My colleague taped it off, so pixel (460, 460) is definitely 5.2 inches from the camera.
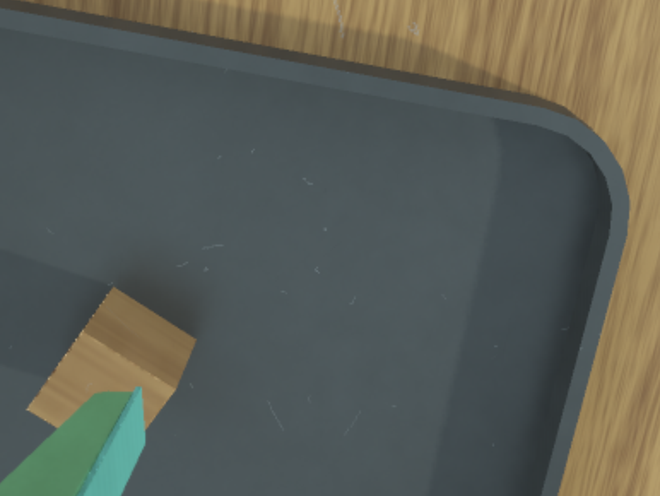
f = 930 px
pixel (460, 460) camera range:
5.2 inches.
